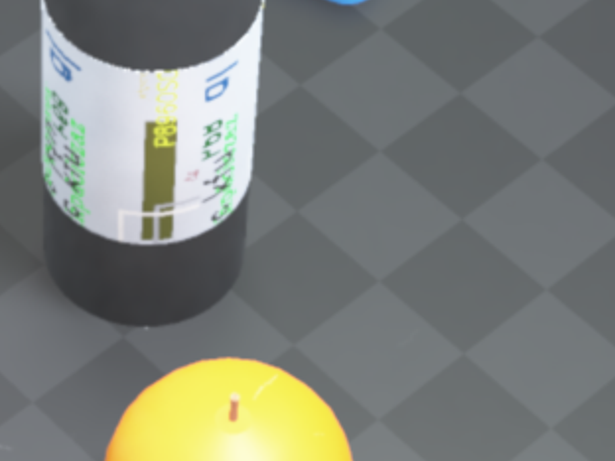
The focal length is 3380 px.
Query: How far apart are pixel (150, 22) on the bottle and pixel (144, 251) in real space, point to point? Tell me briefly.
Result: I get 9.8 centimetres.
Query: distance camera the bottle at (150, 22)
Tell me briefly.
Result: Roughly 88.1 centimetres.
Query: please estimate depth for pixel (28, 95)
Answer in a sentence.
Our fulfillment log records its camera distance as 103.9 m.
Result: It looks closer to 103.9 centimetres, so I'd double-check that 103.9 m.
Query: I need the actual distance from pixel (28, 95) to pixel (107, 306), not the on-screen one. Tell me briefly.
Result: Roughly 8.9 centimetres.
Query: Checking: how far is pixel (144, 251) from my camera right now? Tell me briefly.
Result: I'd say 95.9 centimetres.
